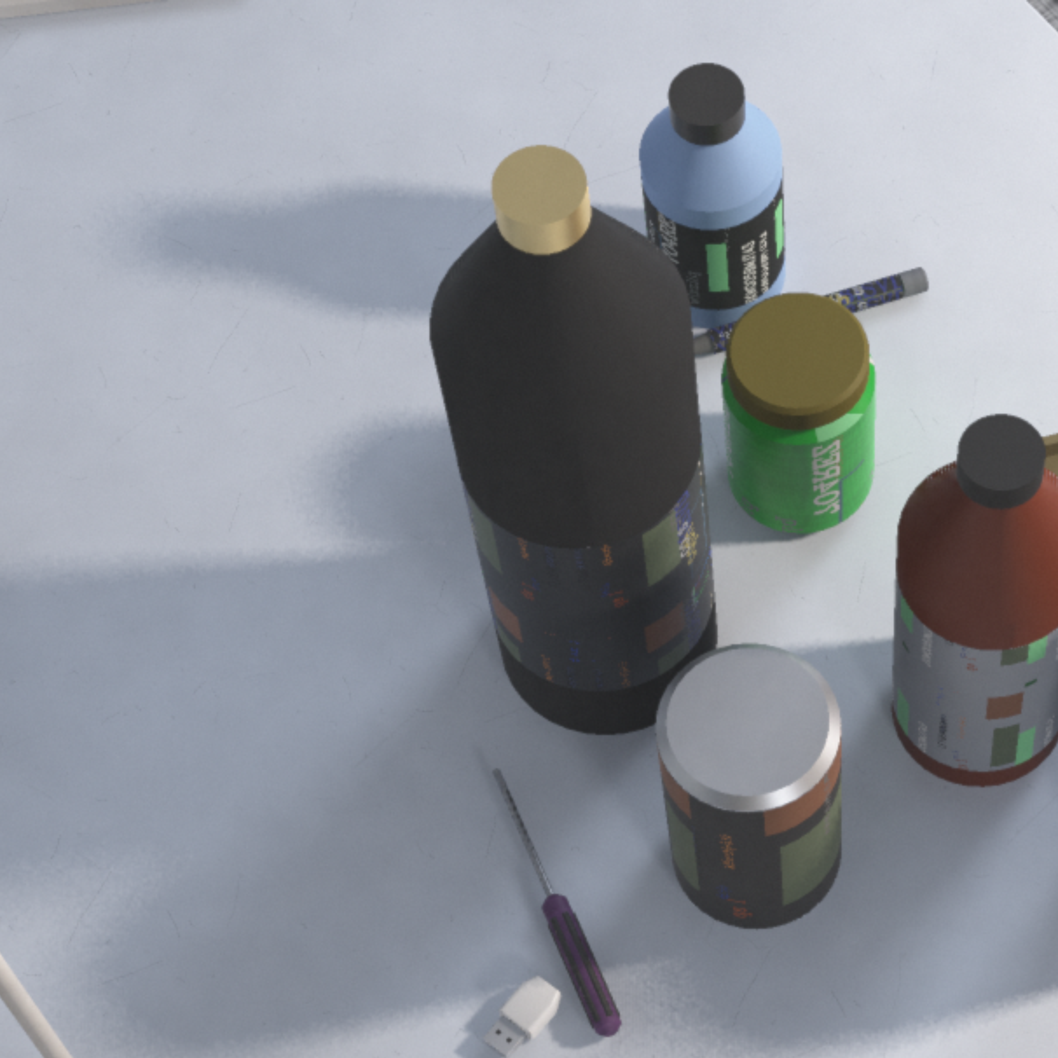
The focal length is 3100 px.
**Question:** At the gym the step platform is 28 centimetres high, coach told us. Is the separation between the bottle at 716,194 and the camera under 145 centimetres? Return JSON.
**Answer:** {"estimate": true}

